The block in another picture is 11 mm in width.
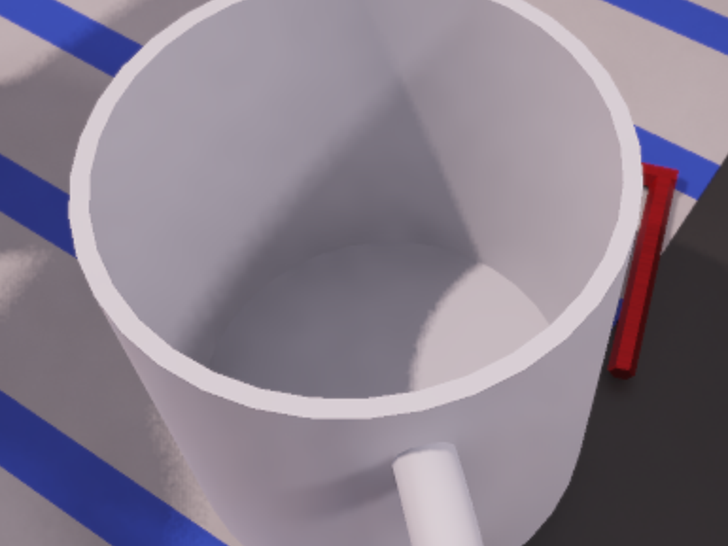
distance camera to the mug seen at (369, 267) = 256 mm
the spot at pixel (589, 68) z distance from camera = 175 mm
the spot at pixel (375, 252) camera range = 258 mm
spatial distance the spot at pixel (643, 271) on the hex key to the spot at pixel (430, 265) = 51 mm
